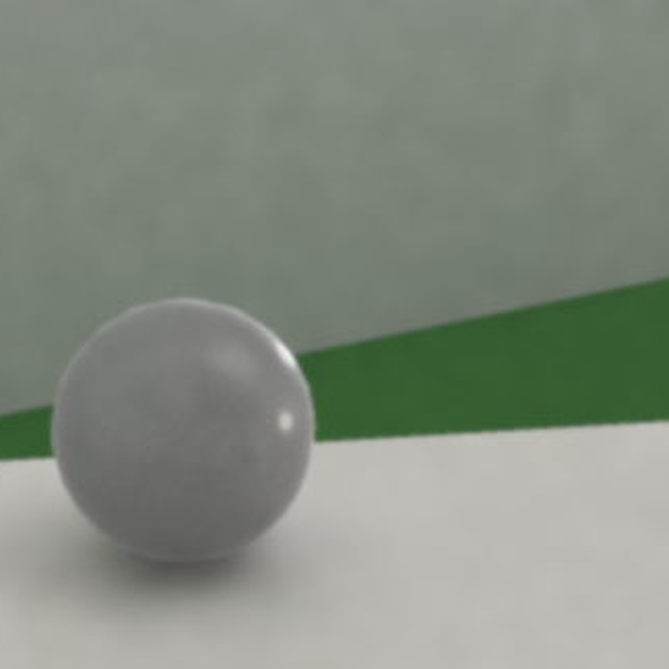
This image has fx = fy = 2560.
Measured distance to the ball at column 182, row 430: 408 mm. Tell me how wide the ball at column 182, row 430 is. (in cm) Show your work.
Depth ≈ 40.8 cm (your figure)
Edge pixels: (52, 430), (312, 430)
Size in pixels = 312 - 52 = 260 px
Actual size = depth * size in pixels / focal length = 40.8 * 260 / 2560 = 4.1 cm
